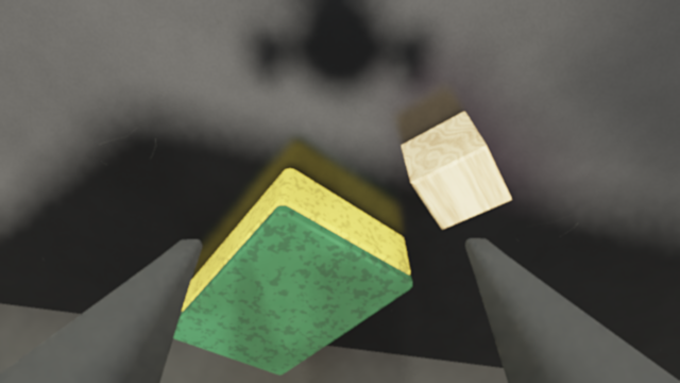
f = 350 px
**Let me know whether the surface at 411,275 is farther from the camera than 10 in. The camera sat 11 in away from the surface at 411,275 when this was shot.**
Yep

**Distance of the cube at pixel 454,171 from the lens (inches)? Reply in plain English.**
That's 6.7 in.

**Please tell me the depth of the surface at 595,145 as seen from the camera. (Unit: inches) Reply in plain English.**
Depth: 8.1 in.

